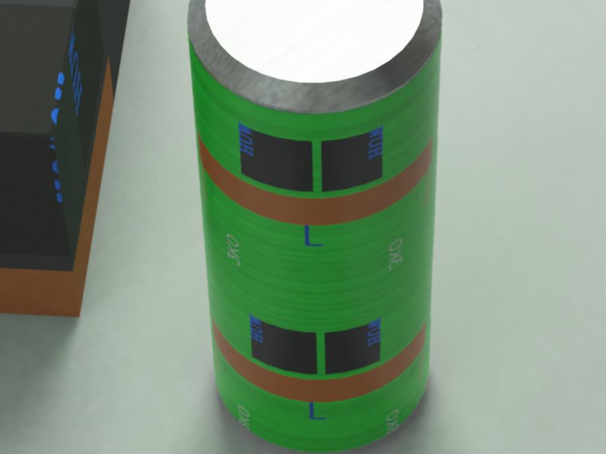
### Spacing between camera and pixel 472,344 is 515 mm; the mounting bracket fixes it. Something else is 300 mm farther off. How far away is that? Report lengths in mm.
That comes to 815 mm.

